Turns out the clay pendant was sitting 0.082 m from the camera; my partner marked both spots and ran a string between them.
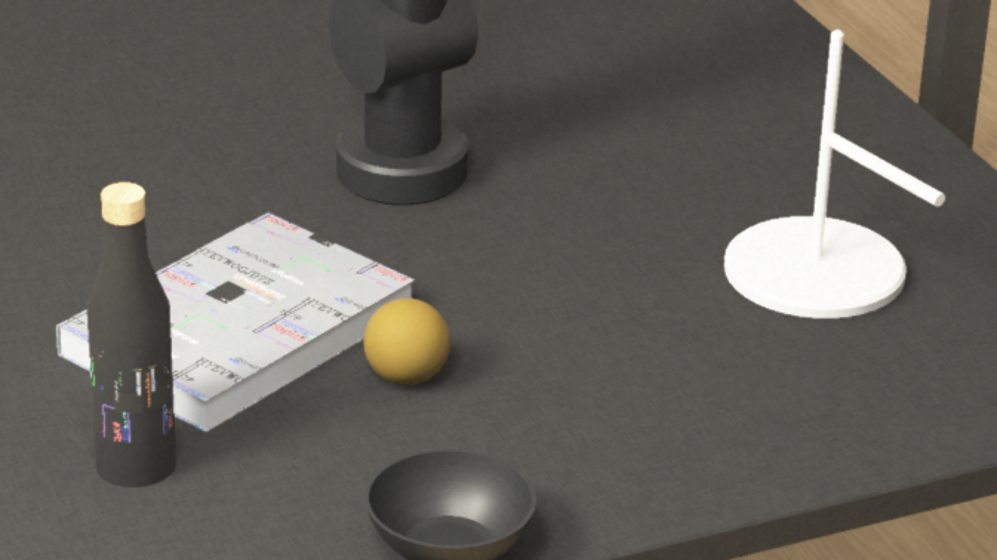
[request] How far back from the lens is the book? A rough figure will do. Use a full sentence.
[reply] The book sits 2.3 m from the camera.
